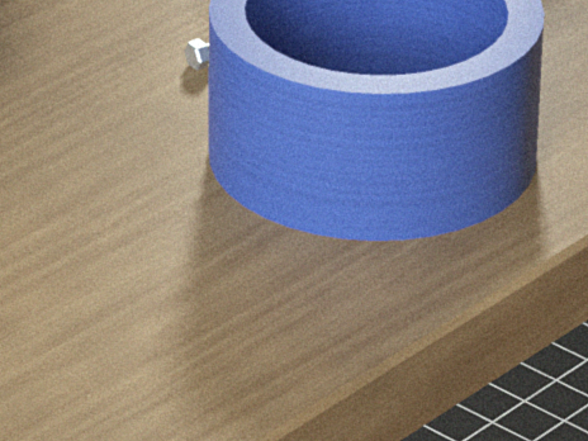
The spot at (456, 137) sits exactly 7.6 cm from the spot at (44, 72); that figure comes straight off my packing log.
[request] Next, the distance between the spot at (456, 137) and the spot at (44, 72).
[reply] 7.6 cm
